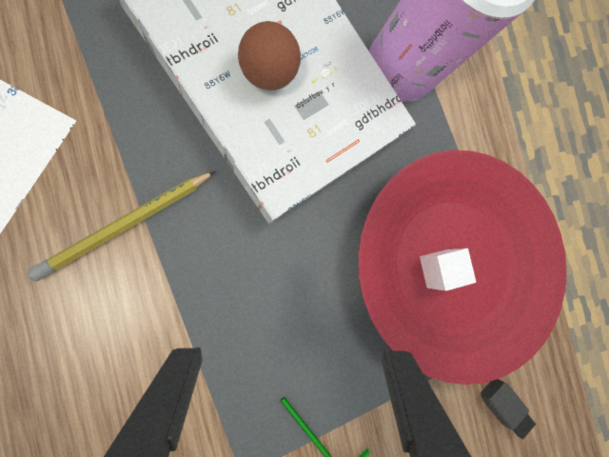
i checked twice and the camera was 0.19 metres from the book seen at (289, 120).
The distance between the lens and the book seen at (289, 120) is 0.19 metres.
